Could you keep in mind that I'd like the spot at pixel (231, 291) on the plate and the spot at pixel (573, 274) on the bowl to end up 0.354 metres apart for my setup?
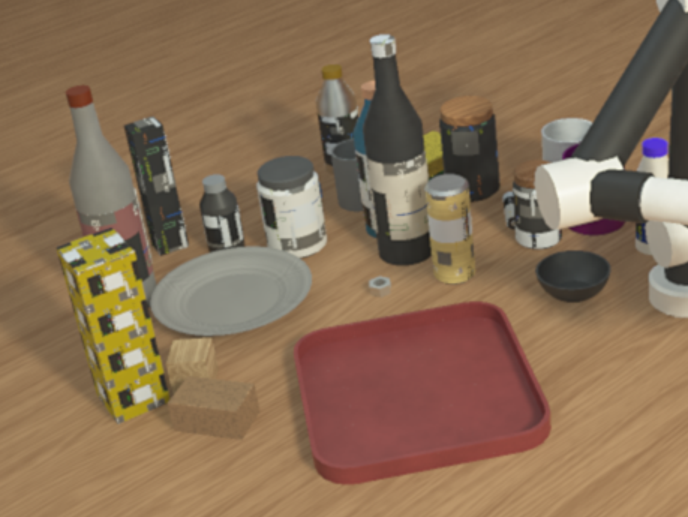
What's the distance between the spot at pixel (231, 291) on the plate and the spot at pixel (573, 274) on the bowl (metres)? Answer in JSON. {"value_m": 0.439}
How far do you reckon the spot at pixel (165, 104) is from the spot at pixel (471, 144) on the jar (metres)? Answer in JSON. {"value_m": 0.709}
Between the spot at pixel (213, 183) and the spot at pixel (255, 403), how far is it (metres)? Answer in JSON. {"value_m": 0.392}
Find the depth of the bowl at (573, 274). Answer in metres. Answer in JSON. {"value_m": 1.546}
